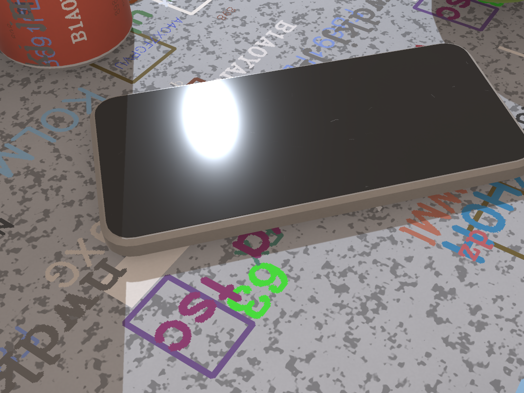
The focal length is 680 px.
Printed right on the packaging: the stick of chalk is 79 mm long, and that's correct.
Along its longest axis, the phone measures 140 mm.
